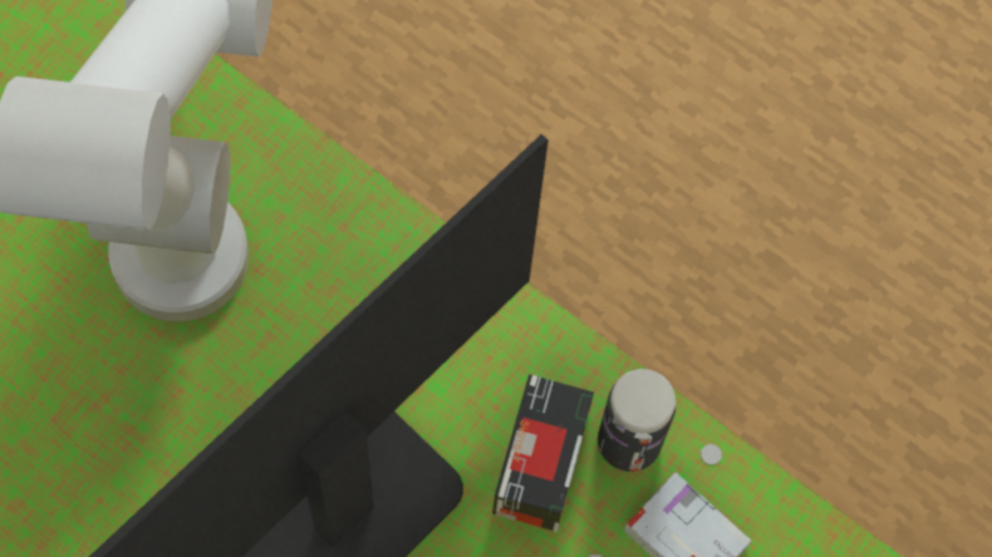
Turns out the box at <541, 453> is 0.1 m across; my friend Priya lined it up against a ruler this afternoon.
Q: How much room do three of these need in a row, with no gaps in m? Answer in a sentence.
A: That would be 0.3 m.
